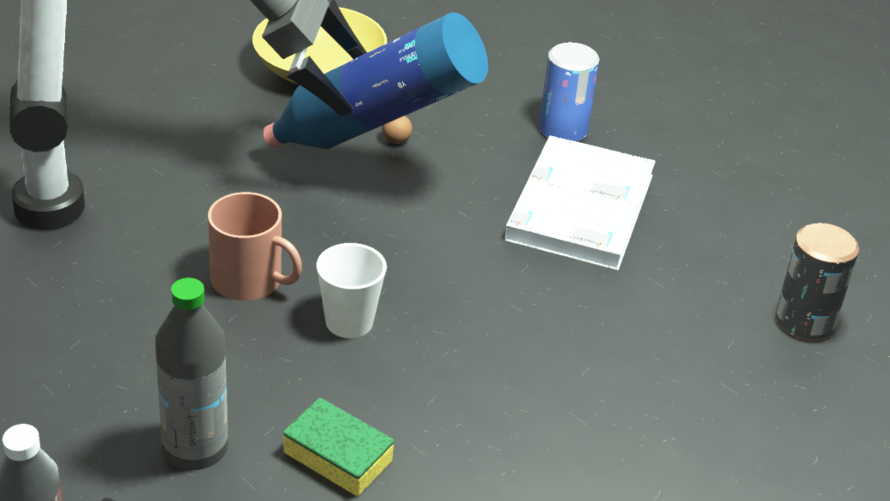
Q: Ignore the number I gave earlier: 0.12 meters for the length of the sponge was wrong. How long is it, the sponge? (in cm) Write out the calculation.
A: Depth ≈ 140.1 cm
Opposite edges: (295, 420), (381, 471)
Apparent span = √((381 - 295)² + (471 - 420)²) = 100 px
Focal length ≈ 1410 px
Real span = depth × apparent span / focal length = 140.1 × 100 / 1410 = 9.9 cm
